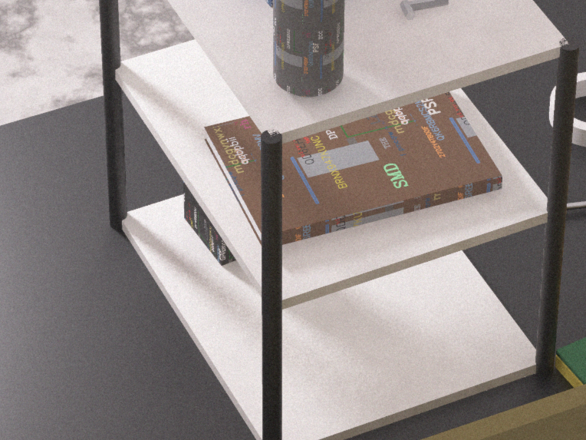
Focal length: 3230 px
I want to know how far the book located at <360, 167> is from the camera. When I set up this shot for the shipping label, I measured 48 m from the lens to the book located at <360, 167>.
I think there's been a mix-up: it looks like 3.16 m, not 48 m.
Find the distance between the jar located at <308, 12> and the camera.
2.87 m
